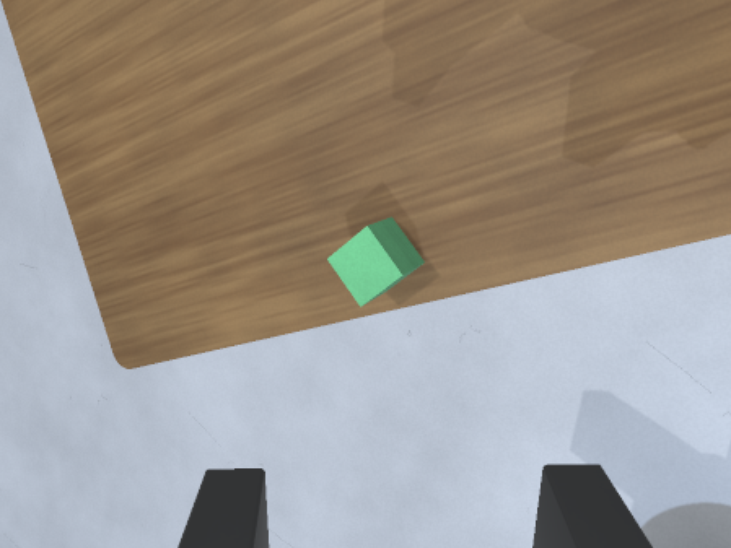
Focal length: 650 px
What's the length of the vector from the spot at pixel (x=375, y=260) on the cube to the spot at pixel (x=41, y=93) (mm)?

~182 mm

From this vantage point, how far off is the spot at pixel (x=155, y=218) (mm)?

~263 mm

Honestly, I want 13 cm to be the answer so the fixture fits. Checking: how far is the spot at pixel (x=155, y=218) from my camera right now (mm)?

~263 mm

